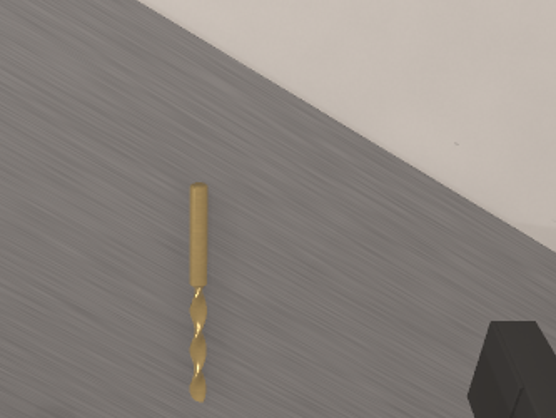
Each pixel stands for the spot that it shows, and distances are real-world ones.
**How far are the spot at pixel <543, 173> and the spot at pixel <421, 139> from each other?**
About 3.4 centimeters.

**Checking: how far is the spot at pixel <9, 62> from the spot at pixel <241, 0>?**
About 6 centimeters.

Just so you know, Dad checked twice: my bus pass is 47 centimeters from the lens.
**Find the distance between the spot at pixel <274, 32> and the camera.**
About 17.2 centimeters.

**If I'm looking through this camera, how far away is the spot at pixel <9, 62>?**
About 16.8 centimeters.

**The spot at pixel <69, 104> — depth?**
About 17.2 centimeters.

